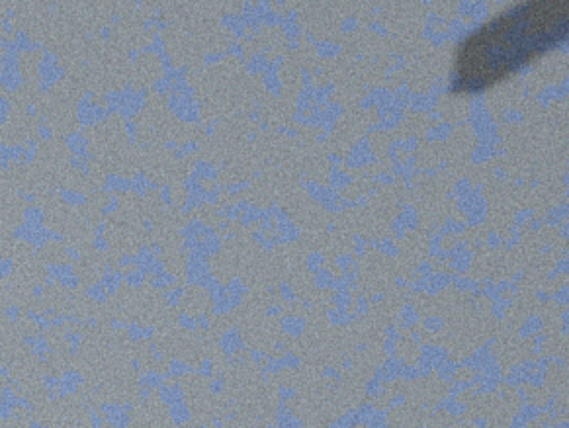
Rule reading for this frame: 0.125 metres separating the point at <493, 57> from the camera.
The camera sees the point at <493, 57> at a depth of 0.125 metres.
